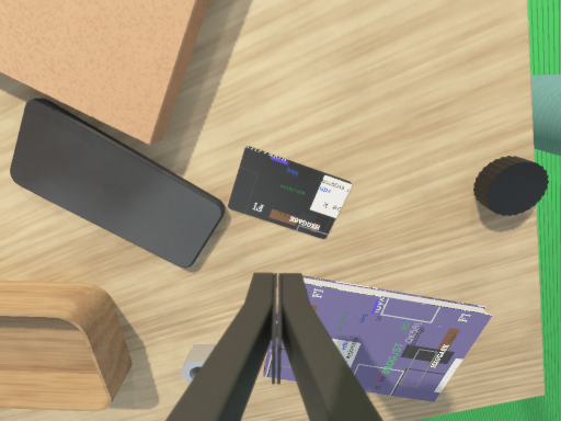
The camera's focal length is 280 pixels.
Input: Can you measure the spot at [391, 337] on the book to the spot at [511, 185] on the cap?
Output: 6.5 inches
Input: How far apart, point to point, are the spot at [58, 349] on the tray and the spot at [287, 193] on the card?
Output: 11.9 inches
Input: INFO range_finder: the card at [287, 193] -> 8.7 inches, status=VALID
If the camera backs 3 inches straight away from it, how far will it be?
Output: 11.7 inches
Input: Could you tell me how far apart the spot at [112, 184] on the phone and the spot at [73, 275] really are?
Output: 4.5 inches
